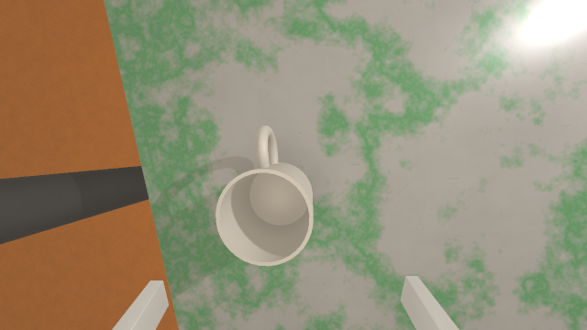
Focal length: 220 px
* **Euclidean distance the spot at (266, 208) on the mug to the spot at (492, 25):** 0.307 metres.
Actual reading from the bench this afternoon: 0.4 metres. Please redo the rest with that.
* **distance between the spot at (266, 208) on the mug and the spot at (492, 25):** 0.4 metres.
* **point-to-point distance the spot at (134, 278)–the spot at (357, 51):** 2.077 metres.
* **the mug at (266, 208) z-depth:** 0.334 metres.
